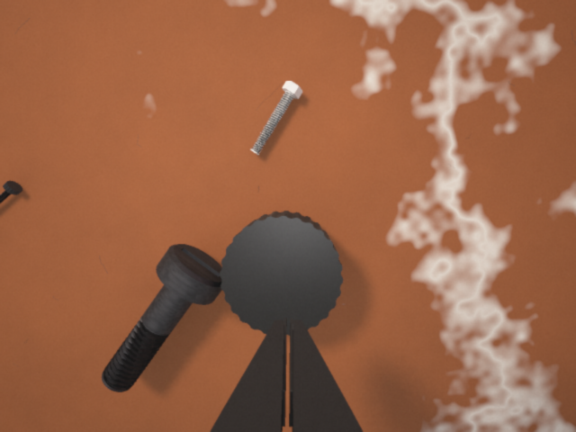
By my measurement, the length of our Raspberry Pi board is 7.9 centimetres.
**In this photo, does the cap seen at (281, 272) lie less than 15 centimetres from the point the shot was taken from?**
Yes

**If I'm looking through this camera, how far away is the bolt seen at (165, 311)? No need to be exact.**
14 centimetres

